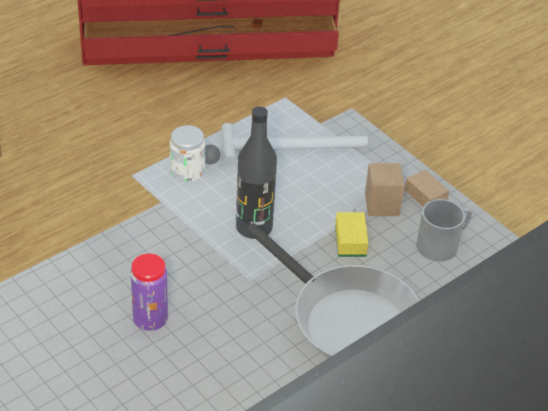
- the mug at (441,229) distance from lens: 233 centimetres
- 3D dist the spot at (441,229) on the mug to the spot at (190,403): 60 centimetres
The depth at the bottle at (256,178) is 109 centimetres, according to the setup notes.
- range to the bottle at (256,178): 109 centimetres
